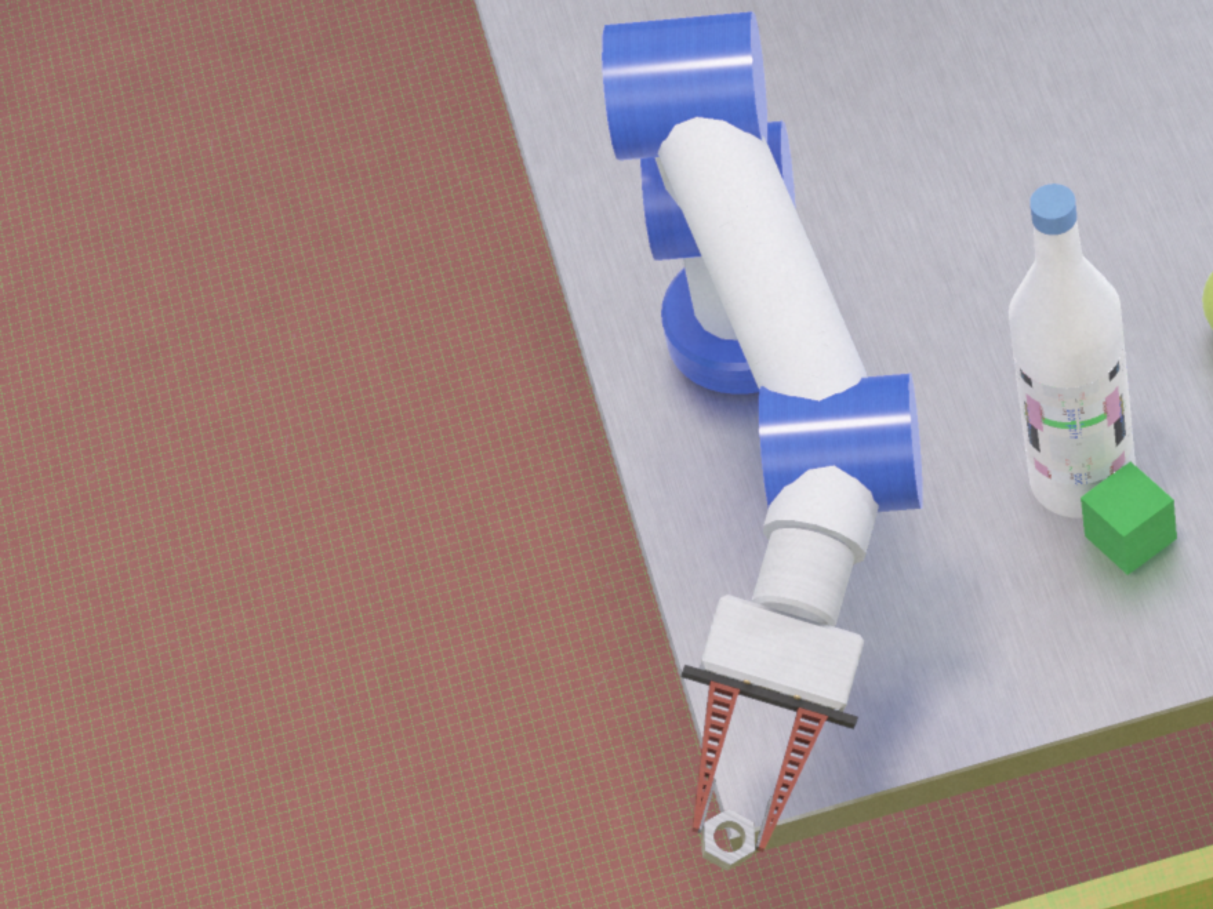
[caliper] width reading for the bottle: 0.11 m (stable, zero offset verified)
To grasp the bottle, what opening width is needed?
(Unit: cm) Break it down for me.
Actual span ≈ 11.0 cm (as stated)
Answer: 11.0 cm
